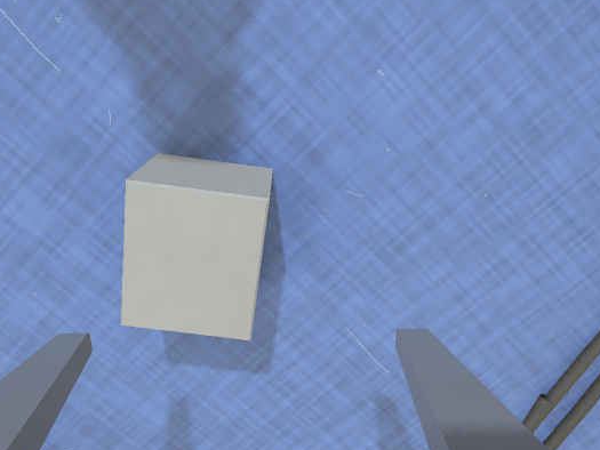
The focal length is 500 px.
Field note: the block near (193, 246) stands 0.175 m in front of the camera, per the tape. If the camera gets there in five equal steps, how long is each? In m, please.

0.035 m.

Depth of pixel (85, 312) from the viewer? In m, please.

Approx. 0.235 m.

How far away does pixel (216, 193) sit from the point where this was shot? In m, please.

Approx. 0.169 m.

